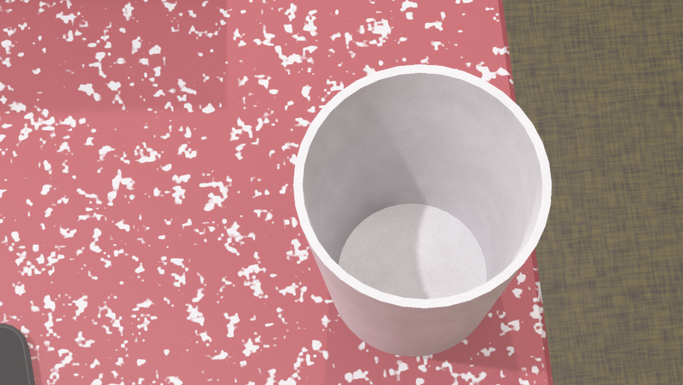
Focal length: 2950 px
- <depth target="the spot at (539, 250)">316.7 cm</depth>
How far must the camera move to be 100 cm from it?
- 216.7 cm
